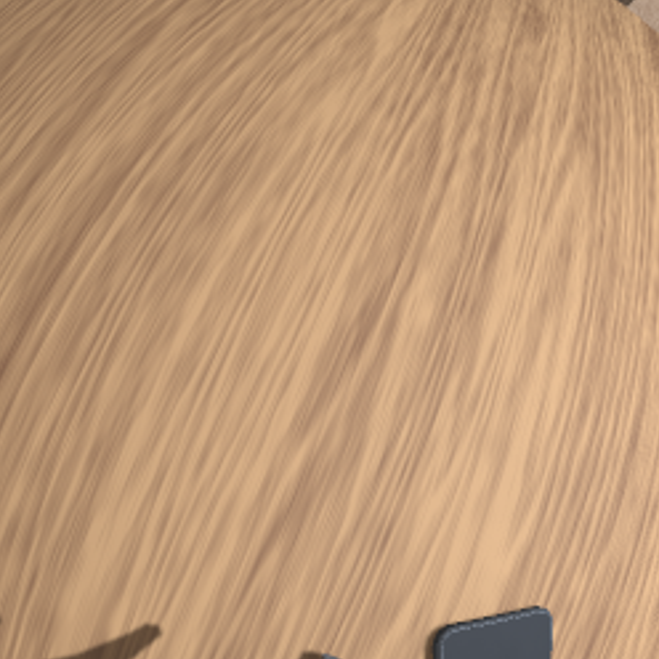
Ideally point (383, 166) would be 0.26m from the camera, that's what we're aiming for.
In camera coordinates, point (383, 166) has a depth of 0.28m.
